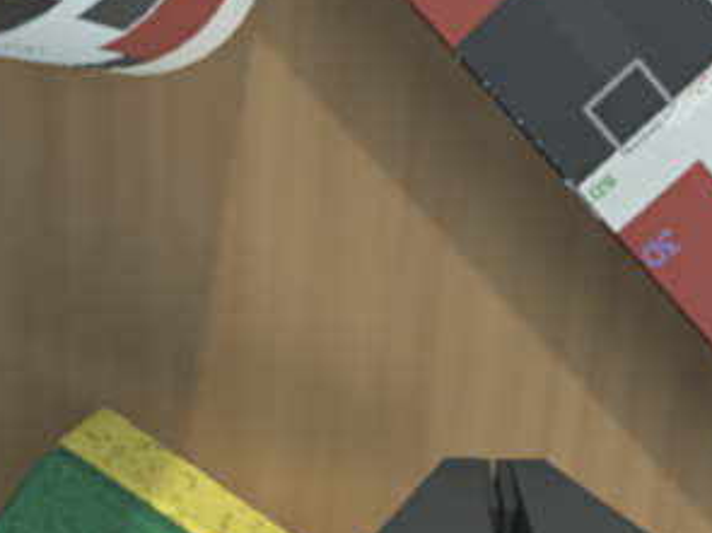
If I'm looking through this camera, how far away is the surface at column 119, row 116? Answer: approx. 16 cm
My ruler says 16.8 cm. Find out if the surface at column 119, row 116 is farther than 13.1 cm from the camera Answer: yes
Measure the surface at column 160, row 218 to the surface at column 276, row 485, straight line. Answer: approx. 5.3 cm
